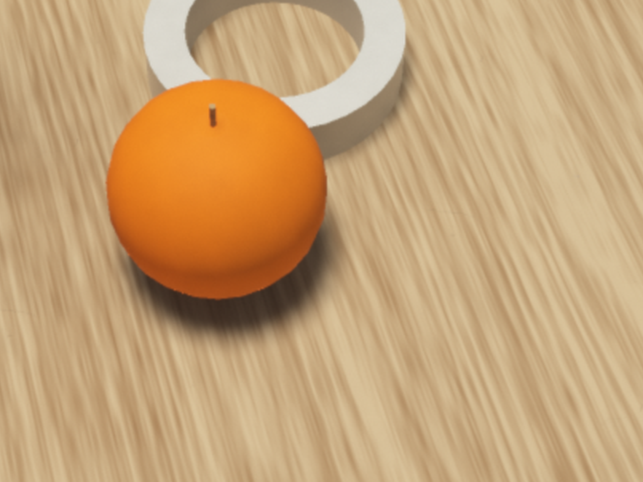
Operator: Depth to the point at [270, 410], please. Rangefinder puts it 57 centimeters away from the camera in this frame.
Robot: 57 centimeters
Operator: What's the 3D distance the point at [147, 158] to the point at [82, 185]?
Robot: 8.7 centimeters
